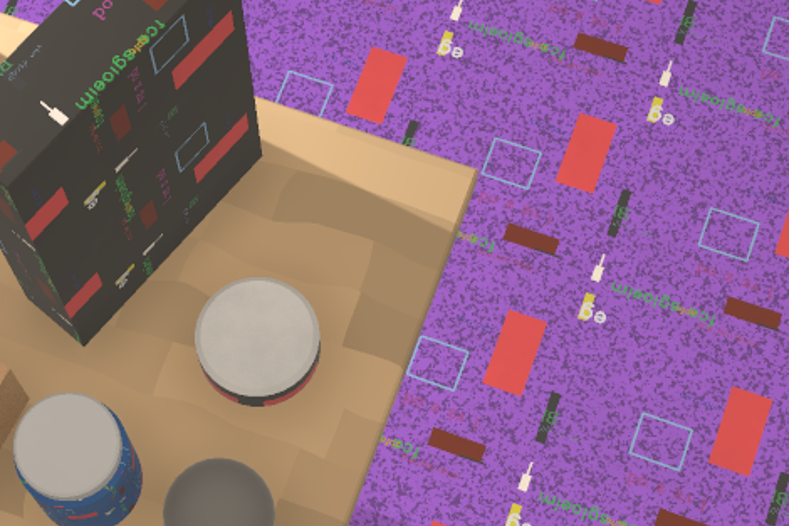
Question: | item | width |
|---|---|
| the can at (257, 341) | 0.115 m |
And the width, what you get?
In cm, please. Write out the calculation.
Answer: Real span ≈ 11.5 cm (your figure)
So the width is 11.5 cm.
